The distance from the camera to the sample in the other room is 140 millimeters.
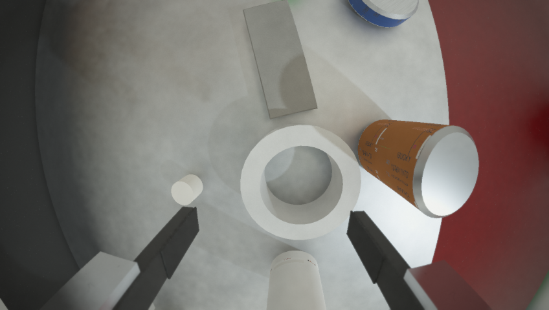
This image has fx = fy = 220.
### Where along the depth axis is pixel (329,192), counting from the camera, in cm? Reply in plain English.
Close to 22.7 centimetres.

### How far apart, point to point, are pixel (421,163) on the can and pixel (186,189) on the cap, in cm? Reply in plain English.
21.5 centimetres or so.

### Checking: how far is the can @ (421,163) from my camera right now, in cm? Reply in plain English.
The can @ (421,163) sits about 11.1 centimetres away.

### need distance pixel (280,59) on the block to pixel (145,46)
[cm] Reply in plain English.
Roughly 17.8 centimetres in a straight line.

